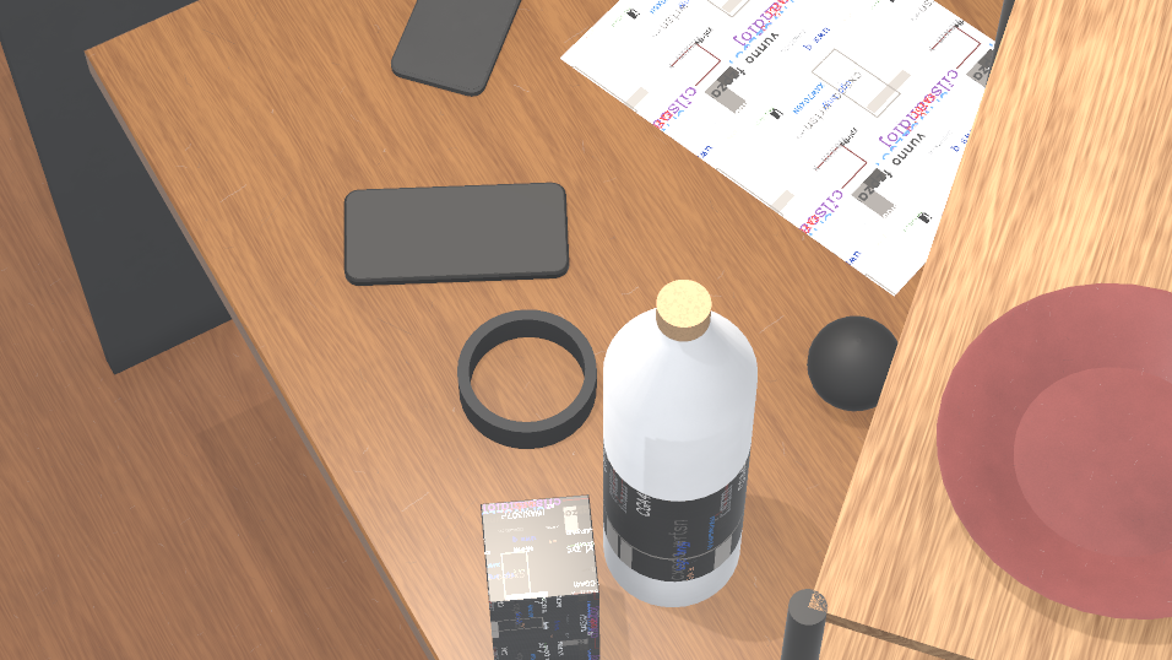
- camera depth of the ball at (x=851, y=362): 1.79 m
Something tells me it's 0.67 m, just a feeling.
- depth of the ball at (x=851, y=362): 1.79 m
